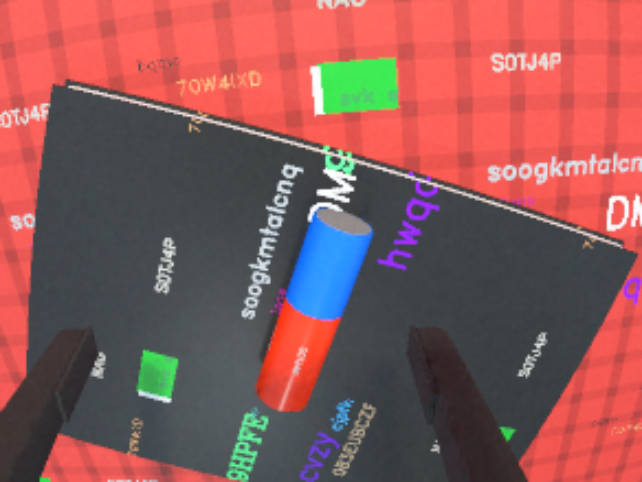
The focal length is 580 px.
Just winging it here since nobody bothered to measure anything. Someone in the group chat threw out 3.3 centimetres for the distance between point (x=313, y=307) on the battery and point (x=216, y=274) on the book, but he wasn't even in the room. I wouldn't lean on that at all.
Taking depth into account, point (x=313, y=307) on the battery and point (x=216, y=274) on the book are 3.5 centimetres apart.
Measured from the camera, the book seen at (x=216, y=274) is 18 centimetres away.
